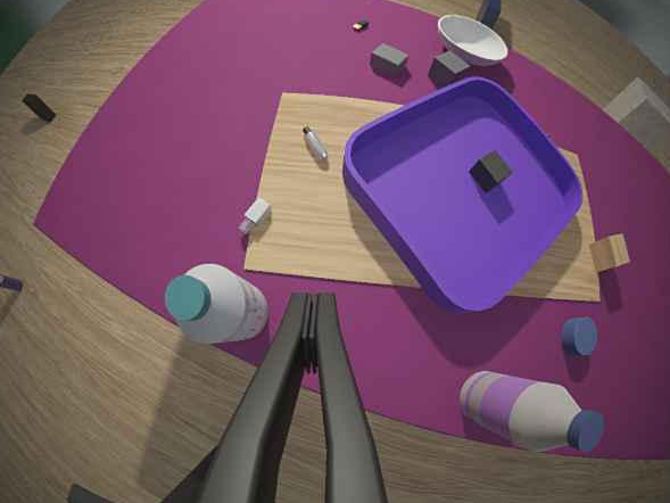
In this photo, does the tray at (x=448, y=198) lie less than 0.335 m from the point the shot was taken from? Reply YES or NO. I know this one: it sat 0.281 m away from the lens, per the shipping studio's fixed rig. YES
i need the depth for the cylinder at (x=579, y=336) 0.231 m
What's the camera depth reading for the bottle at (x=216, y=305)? 0.159 m
